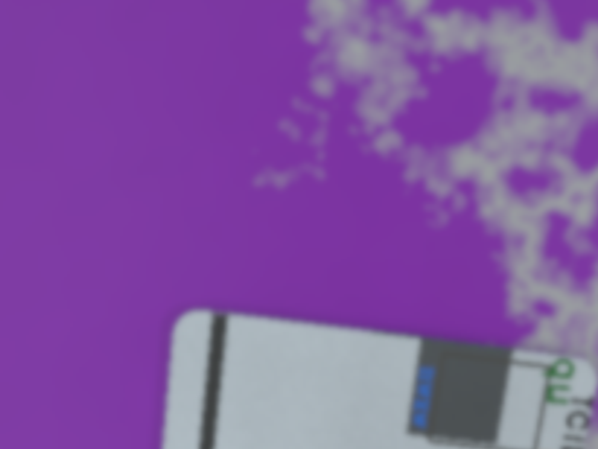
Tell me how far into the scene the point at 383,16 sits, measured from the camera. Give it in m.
0.13
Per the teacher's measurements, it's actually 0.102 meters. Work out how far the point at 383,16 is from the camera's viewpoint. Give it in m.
0.102
